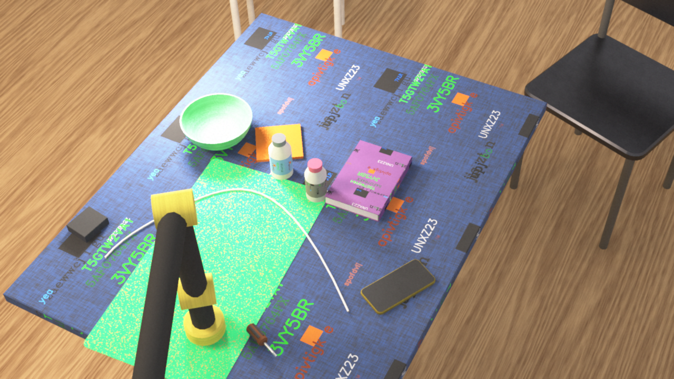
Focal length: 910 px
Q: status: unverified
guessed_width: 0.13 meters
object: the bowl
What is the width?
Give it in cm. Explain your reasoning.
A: Depth: about 206.3 cm
Edge pixels: (180, 121), (250, 121)
Apparent span = 250 - 180 = 70 px
Physical span = depth * apparent span / focal length = 206.3 * 70 / 910 = 15.9 cm
